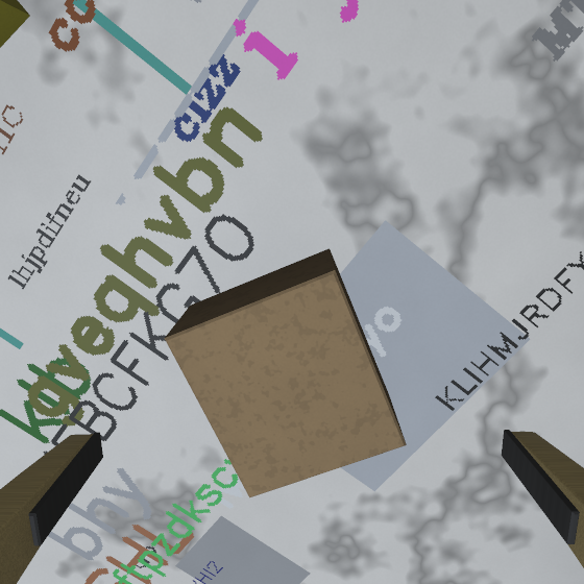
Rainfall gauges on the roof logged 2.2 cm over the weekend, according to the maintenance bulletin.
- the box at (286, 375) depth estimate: 14.4 cm
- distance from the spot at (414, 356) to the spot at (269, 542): 10.9 cm
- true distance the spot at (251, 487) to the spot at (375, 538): 8.2 cm
